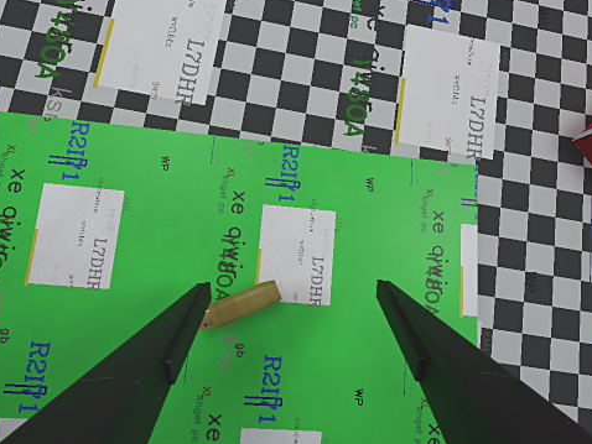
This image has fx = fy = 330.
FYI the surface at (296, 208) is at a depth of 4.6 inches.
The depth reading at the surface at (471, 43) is 5.7 inches.
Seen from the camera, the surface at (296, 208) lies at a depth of 4.6 inches.
